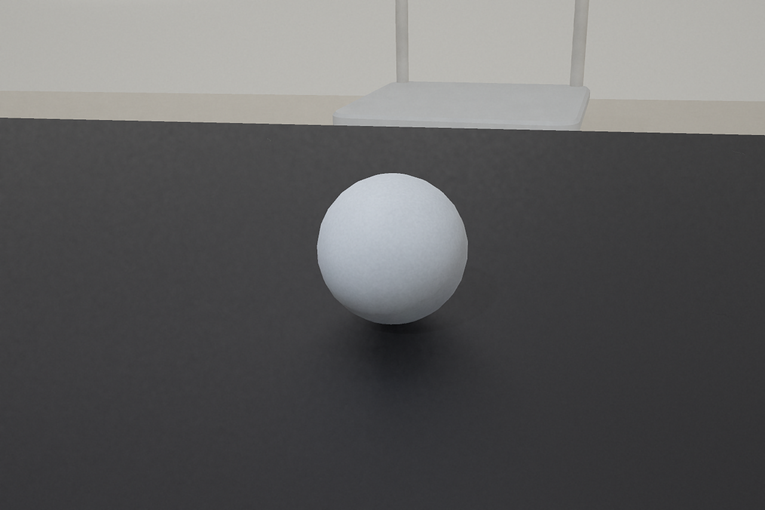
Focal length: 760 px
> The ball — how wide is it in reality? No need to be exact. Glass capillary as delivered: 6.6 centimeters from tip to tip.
About 4 centimeters
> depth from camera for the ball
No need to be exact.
About 19 centimeters
